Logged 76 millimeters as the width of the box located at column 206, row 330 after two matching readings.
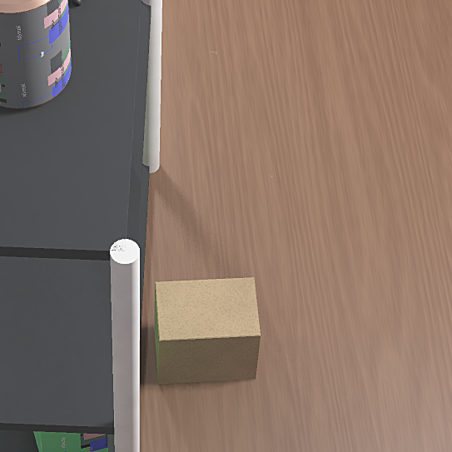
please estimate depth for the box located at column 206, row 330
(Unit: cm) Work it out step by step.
True size ≈ 7.6 cm (as stated)
Endpoints: (155, 333), (259, 328)
Apparent size = sqrt((259 - 155)^2 + (333 - 328)^2) = 104 px
Focal length ≈ 1770 px
Distance = focal length * true size / apparent size = 1770 * 7.6 / 104 = 129.3 cm
